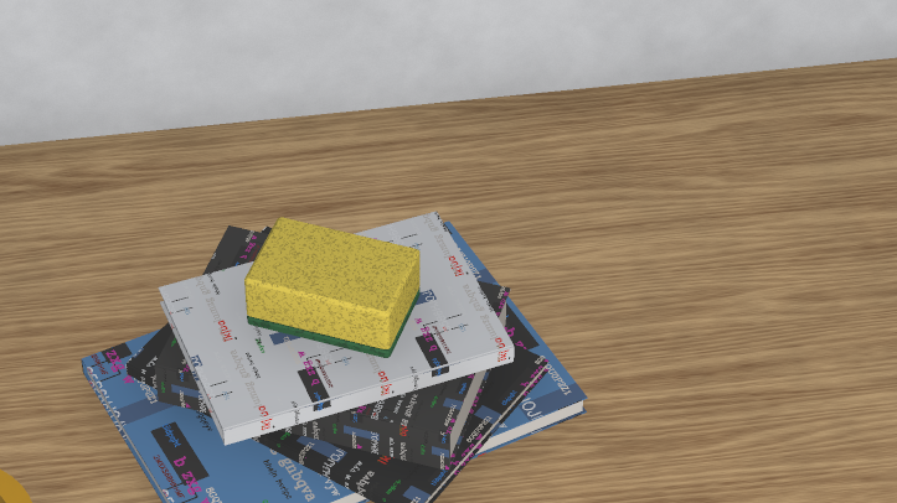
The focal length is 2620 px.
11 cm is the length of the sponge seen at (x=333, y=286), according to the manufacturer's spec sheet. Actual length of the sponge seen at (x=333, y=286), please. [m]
0.11 m
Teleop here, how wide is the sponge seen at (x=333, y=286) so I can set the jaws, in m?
0.08 m
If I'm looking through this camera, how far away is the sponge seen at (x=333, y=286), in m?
1.71 m
